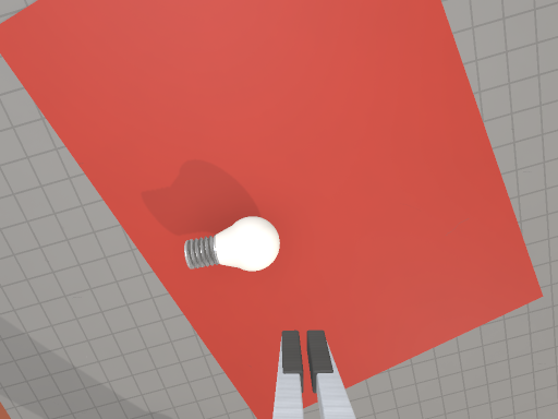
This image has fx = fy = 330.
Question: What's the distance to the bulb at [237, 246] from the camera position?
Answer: Approximately 26 centimeters.

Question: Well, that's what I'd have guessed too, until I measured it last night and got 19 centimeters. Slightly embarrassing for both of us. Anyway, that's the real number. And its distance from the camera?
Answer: 19 centimeters.

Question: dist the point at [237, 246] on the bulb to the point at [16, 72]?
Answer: Approximately 16.1 centimeters.

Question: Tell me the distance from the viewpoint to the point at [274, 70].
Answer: Approximately 19.6 centimeters.

